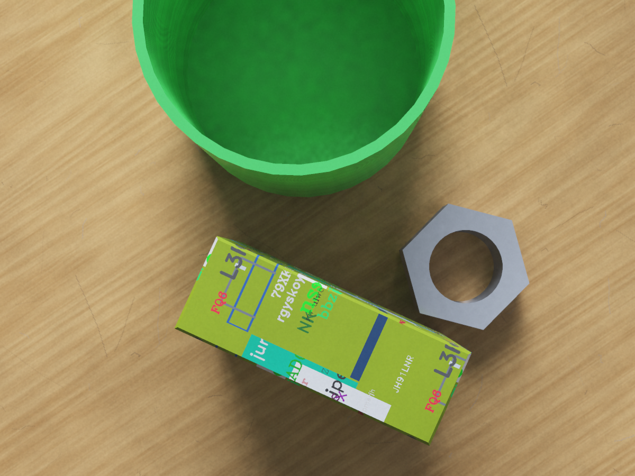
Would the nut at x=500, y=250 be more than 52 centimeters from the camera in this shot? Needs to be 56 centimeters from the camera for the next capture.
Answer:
no
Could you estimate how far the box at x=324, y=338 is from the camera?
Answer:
30 centimeters
